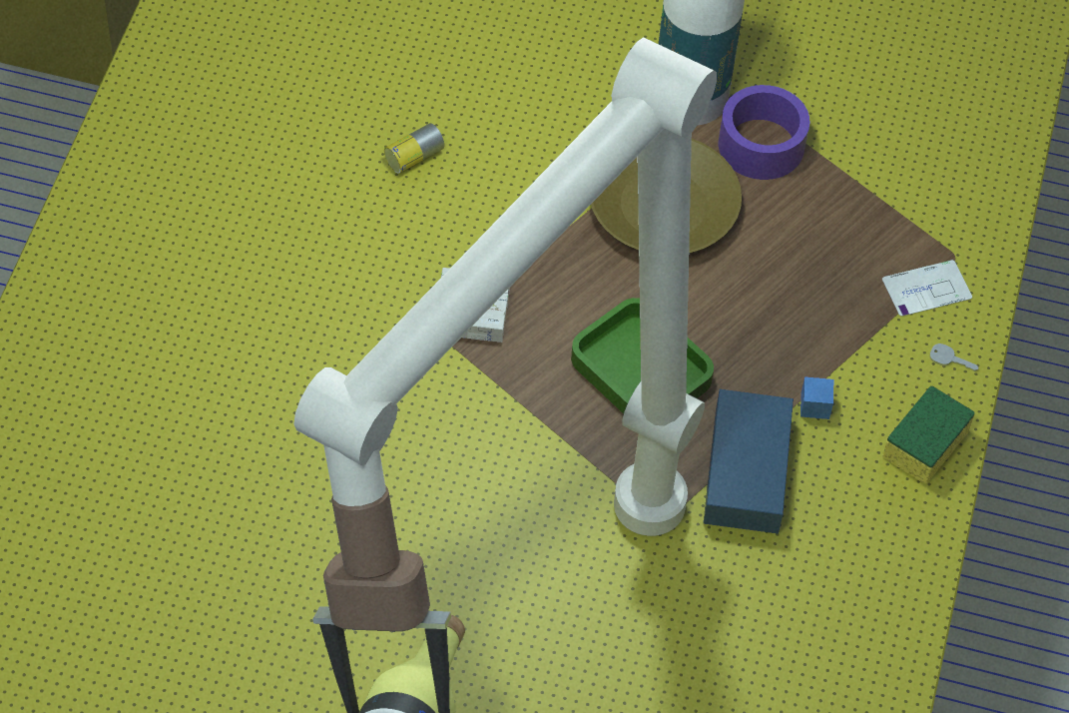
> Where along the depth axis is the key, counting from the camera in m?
2.78 meters.
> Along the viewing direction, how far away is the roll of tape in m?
2.94 meters.
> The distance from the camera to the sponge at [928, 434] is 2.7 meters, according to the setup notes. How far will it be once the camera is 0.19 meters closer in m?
2.51 meters.
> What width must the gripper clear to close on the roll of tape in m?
0.1 meters.
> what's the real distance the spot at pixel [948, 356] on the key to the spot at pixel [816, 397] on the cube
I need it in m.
0.17 meters.
